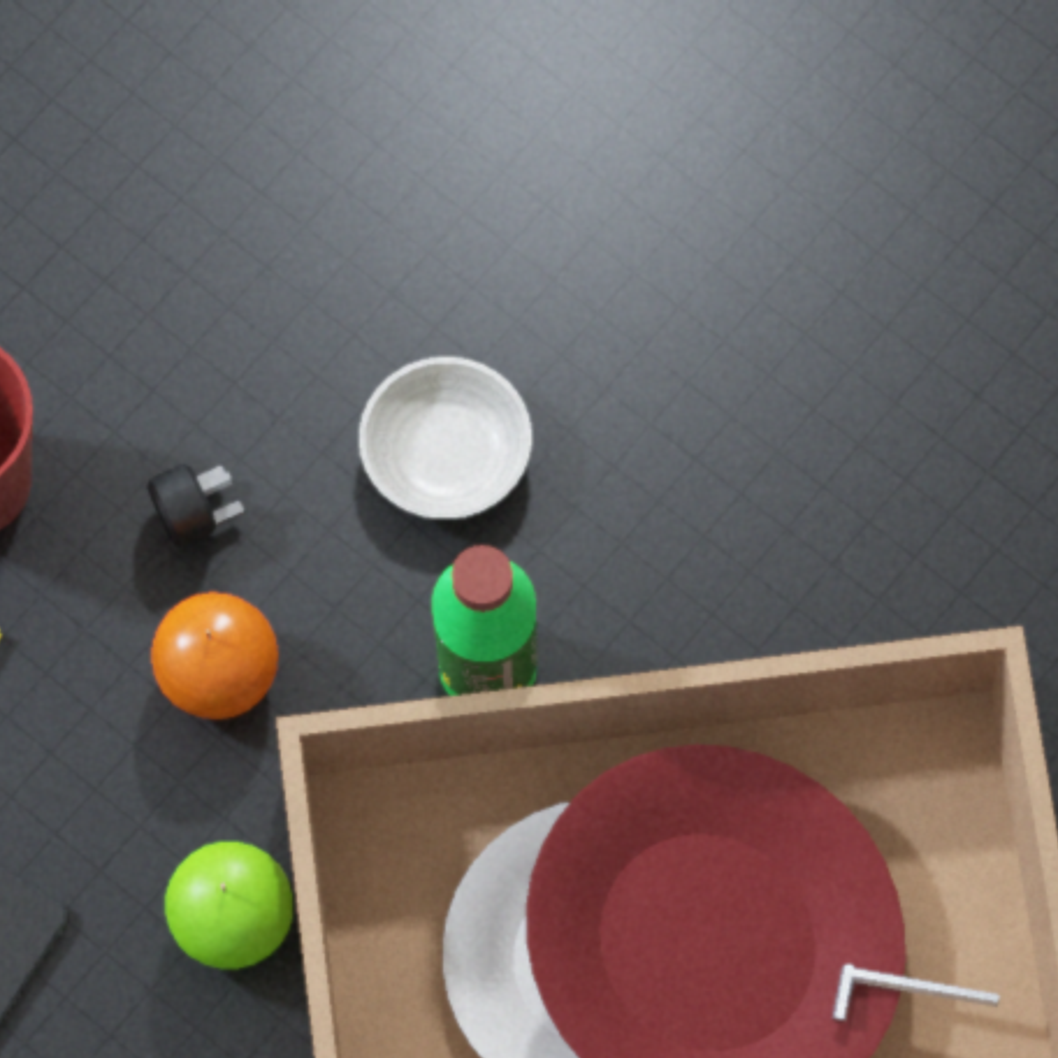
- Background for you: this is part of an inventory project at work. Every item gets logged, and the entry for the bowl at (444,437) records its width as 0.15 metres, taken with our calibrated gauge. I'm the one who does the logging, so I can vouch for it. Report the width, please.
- 0.15 metres
